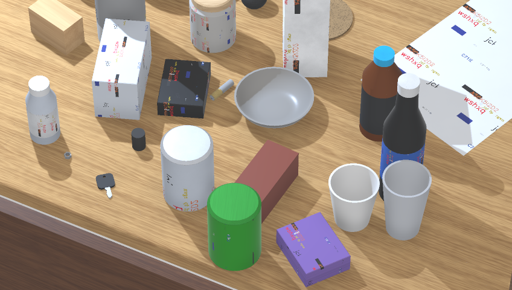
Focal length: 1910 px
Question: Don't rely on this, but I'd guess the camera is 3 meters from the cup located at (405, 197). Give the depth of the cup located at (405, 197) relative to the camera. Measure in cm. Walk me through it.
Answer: Actual size ~ 5.8 cm
Endpoints: (384, 200), (426, 200)
Size in the image = 426 - 384 = 42 px
Depth = focal length * actual size / size in the image = 1910 * 5.8 / 42 = 263.8 cm
